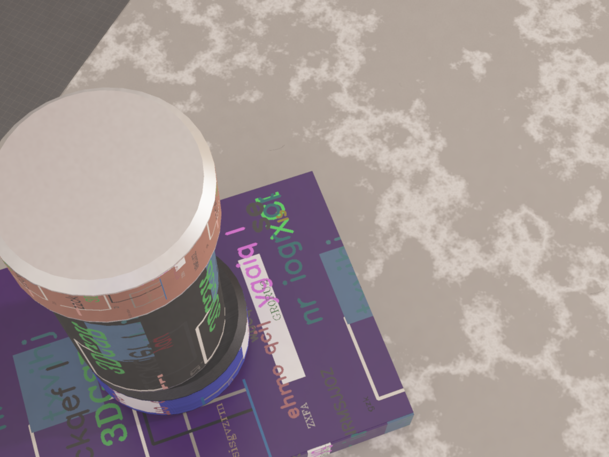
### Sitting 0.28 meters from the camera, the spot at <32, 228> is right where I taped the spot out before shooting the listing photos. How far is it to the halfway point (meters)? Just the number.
0.14

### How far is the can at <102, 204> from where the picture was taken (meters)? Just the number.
0.284

